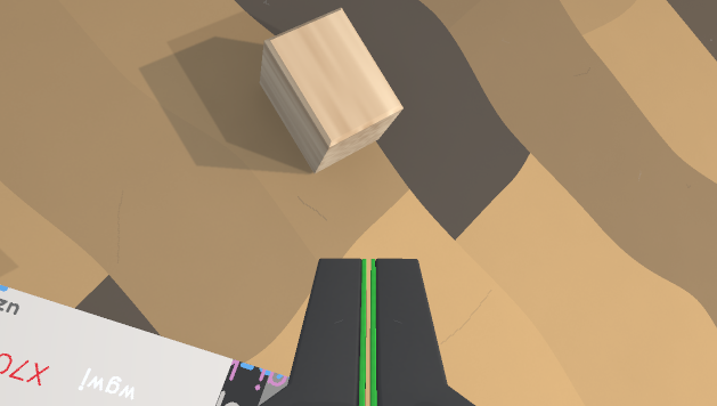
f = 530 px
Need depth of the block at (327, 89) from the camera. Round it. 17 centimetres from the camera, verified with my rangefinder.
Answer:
17 centimetres
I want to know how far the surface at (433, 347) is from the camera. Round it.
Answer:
8 centimetres
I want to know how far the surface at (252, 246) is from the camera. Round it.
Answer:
19 centimetres
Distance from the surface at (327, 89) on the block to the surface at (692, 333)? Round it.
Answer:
19 centimetres
